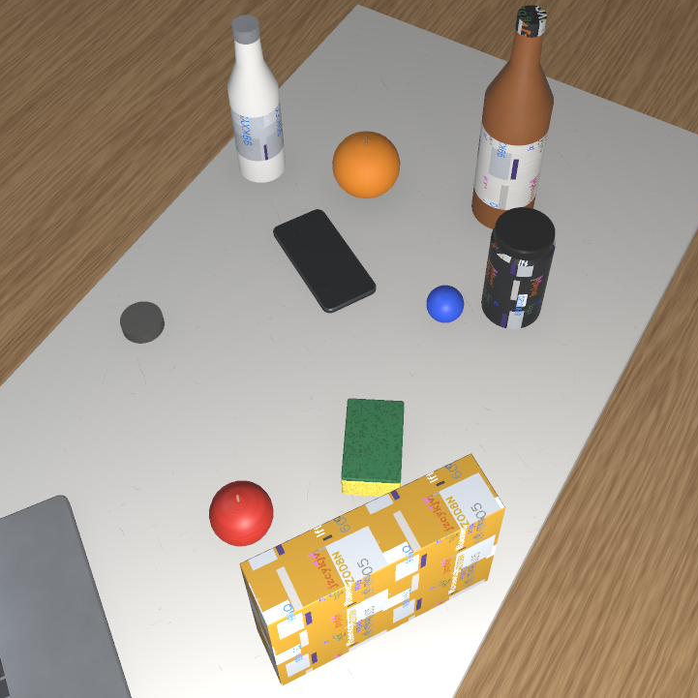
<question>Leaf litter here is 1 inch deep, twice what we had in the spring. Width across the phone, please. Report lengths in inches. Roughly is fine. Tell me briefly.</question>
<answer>In reality, the phone is 3 inches wide.</answer>
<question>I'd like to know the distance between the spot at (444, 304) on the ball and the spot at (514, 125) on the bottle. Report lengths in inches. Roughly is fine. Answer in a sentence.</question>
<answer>The distance from the spot at (444, 304) on the ball to the spot at (514, 125) on the bottle is 8 inches.</answer>
